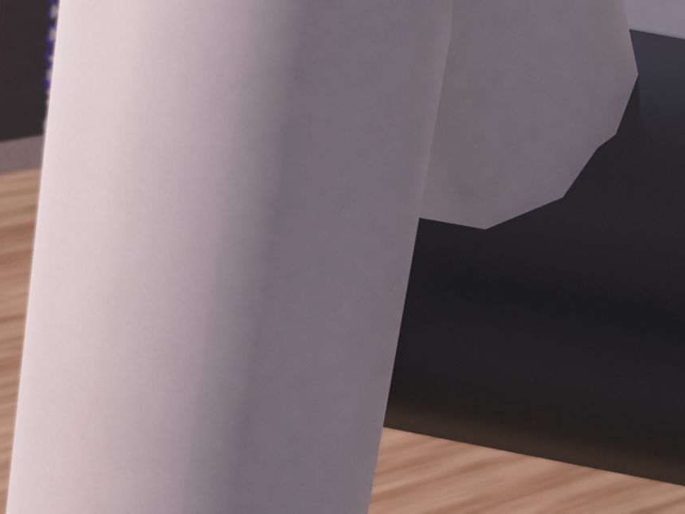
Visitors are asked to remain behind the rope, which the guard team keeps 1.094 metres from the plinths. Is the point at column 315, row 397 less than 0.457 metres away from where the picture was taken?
Yes
